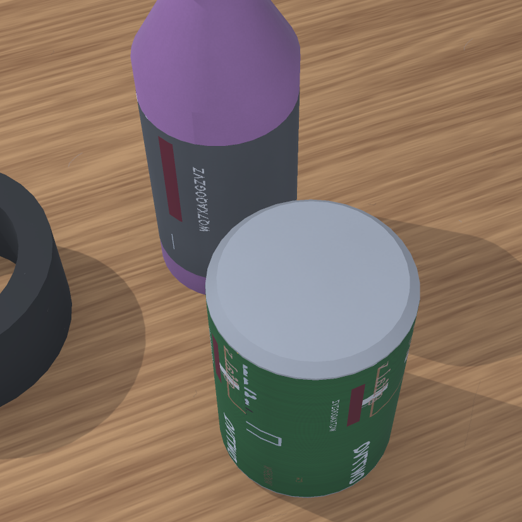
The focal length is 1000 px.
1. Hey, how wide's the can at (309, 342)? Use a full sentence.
For the can at (309, 342), the width is 2.8 inches.
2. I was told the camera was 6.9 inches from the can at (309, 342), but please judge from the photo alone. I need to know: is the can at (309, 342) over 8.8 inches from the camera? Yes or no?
yes
